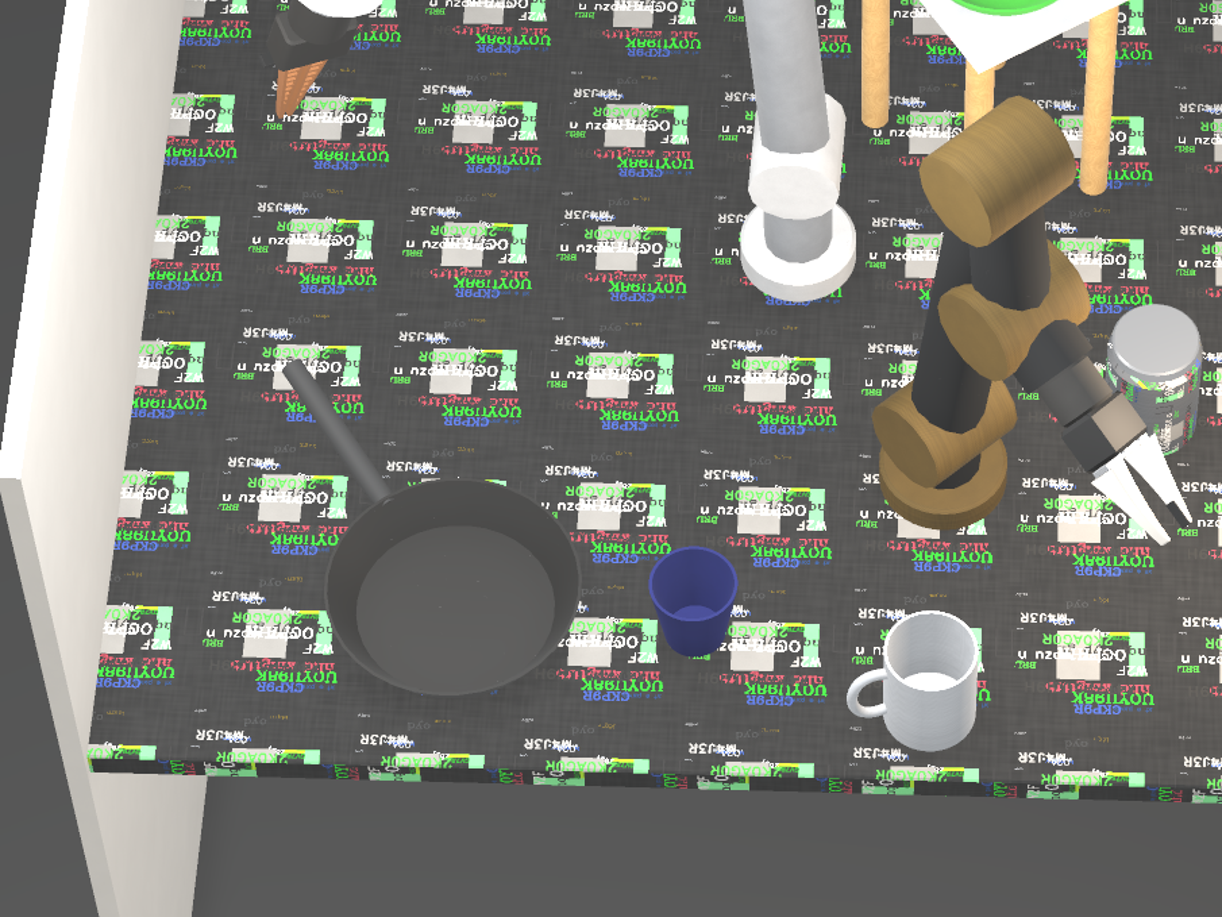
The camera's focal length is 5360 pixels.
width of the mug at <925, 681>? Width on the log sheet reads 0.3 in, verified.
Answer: Roughly 0.3 ft. The 0.3 in figure must have the wrong number or unit.
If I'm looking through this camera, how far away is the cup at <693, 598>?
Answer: About 16.4 ft
